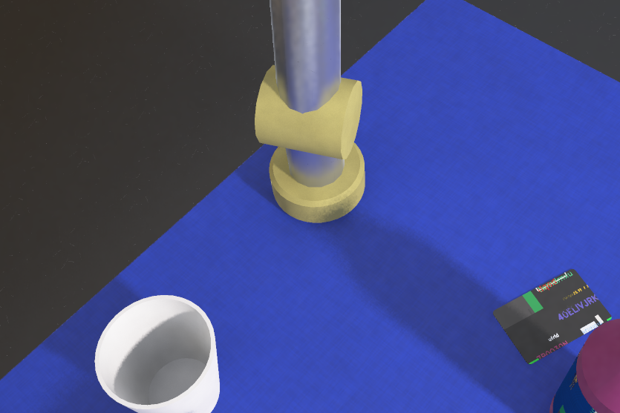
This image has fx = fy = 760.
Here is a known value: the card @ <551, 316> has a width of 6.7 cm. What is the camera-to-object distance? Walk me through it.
Actual span = 6.7 cm (given)
Edges: (536, 287), (567, 342)
Span in pixels = sqrt((567 - 536)^2 + (342 - 287)^2) = 63 px
Distance from the camera = focal length * actual span / span in pixels = 760 * 6.7 / 63 = 80.8 cm
